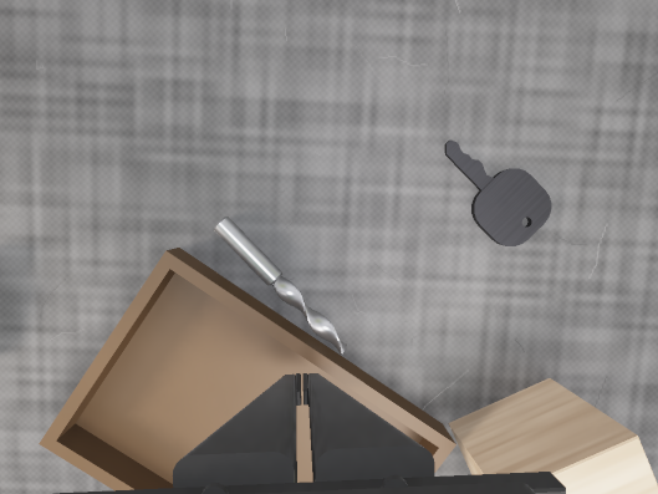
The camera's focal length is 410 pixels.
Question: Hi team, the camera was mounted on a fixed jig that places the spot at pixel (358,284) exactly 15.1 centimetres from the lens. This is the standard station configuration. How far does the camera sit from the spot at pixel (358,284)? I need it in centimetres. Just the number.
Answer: 15.1

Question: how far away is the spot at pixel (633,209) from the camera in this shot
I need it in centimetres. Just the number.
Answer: 15.5

